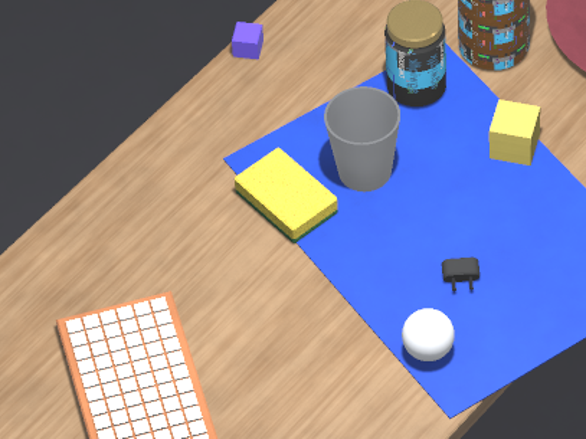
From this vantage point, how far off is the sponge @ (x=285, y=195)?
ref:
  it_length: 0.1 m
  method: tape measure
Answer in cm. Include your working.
Real size = 10.0 cm, as given
Edge pixels: (252, 165), (320, 225)
Size in pixels = sqrt((320 - 252)^2 + (225 - 165)^2) = 91 px
Focal length: about 3250 px
Depth = focal length * real size / size in pixels = 3250 * 10.0 / 91 = 357.1 cm
